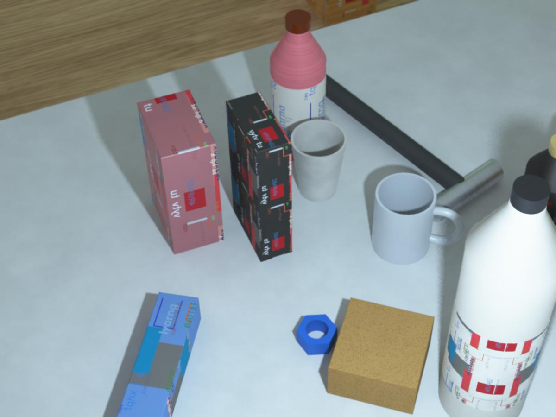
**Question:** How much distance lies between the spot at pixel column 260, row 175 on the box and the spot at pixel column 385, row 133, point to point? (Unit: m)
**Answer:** about 0.275 meters

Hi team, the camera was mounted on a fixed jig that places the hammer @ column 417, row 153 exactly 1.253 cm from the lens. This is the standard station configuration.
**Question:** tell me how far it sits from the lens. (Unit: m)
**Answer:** About 1.253 meters, going by the photo. Is 1.253 cm a typo?

